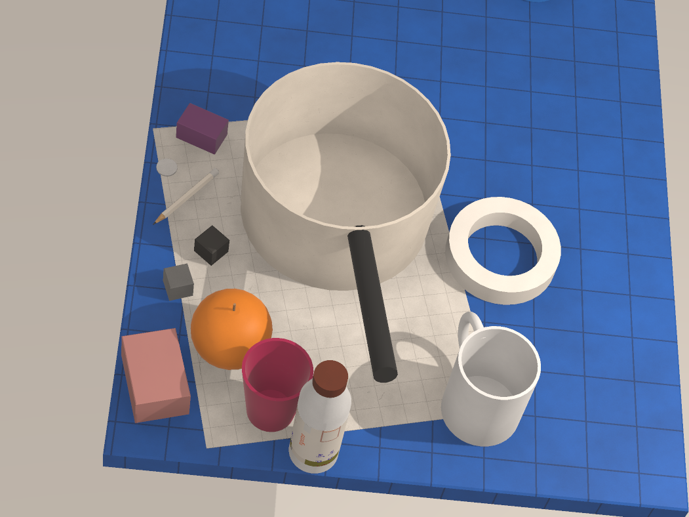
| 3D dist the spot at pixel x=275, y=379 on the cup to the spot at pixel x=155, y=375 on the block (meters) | 0.11 |
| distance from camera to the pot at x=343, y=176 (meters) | 1.75 |
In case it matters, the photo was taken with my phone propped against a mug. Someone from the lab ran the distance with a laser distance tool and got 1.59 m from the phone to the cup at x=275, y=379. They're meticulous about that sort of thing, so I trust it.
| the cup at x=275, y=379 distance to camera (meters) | 1.59 |
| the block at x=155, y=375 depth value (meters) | 1.56 |
